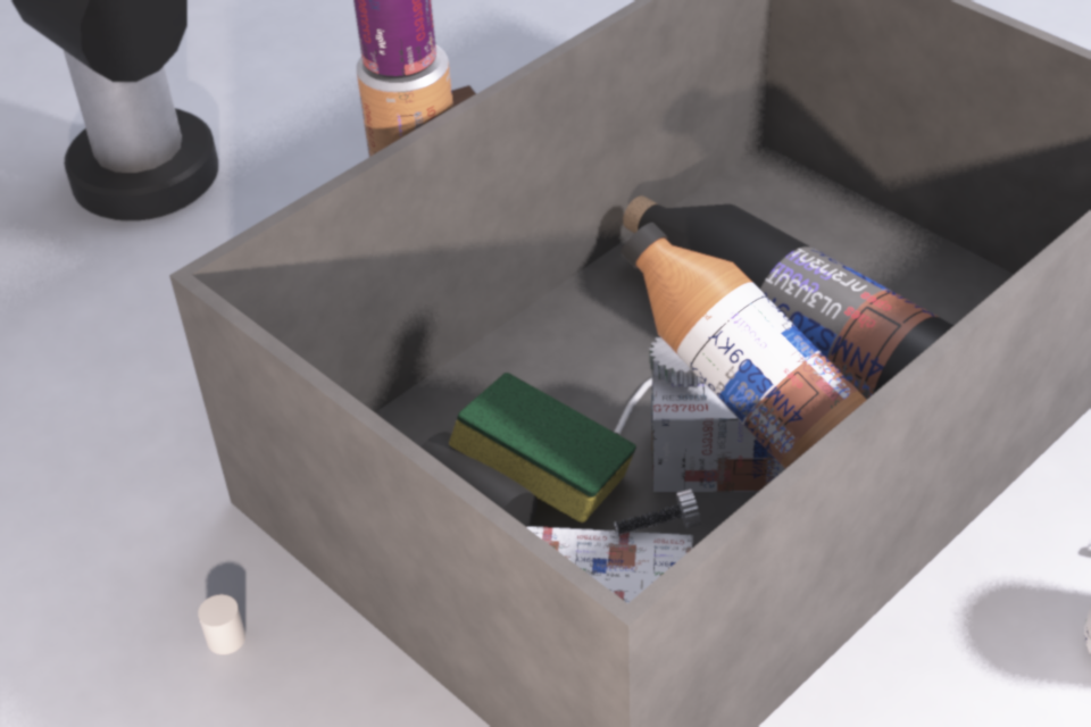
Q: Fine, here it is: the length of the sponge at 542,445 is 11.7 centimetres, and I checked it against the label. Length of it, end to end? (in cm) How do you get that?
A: Real size: about 11.7 cm (your figure)
So the length is 11.7 cm.
